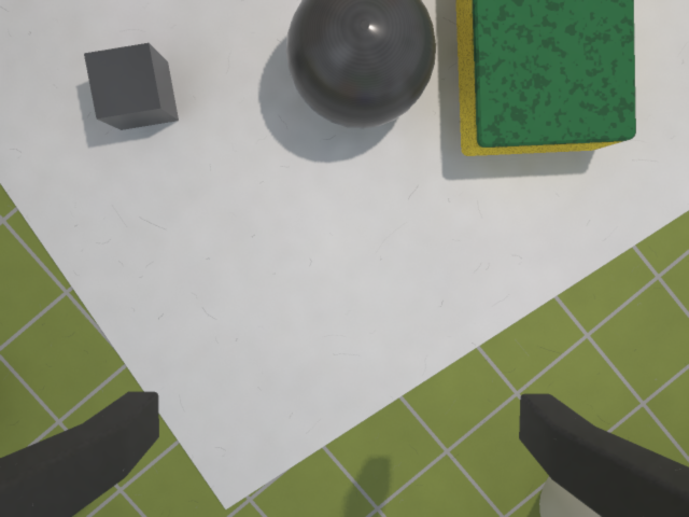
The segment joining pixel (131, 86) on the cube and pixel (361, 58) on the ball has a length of 0.11 meters.
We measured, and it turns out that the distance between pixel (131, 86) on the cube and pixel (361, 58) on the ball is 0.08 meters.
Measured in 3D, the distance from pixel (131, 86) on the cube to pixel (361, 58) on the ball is 0.08 meters.
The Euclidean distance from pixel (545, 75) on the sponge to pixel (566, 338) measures 0.1 meters.
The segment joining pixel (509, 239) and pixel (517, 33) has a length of 0.07 meters.
